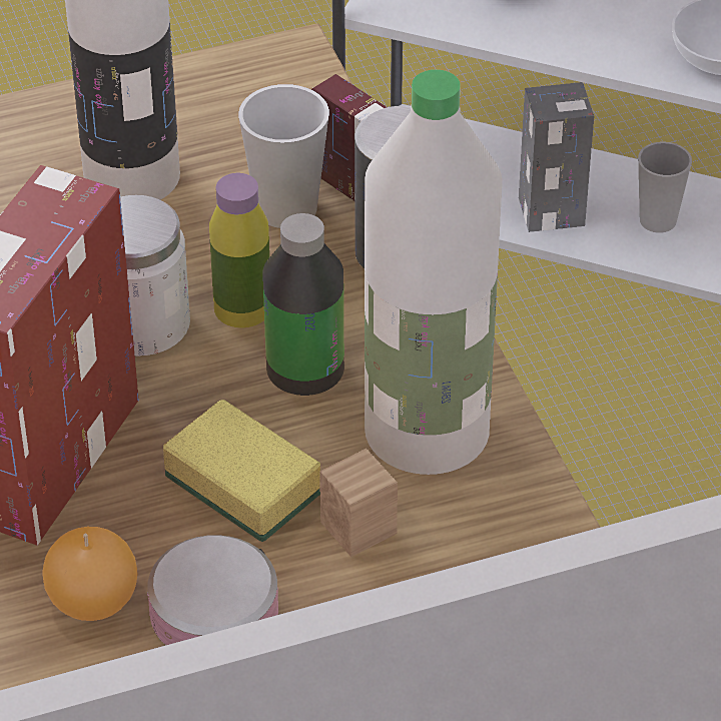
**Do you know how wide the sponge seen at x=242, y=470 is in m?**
0.07 metres

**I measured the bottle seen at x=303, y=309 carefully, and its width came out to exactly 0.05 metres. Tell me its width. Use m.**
0.05 metres

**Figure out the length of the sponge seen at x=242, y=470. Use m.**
0.09 metres

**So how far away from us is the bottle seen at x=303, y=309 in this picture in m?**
1.61 metres

